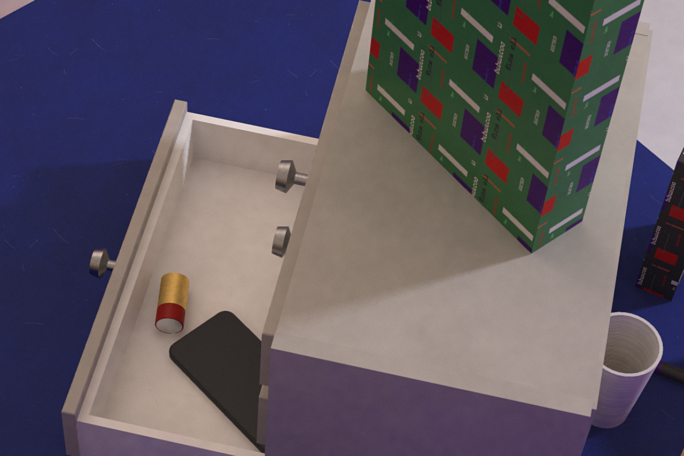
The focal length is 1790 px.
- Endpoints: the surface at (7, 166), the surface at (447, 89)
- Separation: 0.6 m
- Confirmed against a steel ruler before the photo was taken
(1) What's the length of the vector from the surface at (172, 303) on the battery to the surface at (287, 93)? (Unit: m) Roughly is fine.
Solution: 0.3 m
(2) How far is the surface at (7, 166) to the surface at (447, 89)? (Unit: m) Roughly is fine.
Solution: 0.6 m
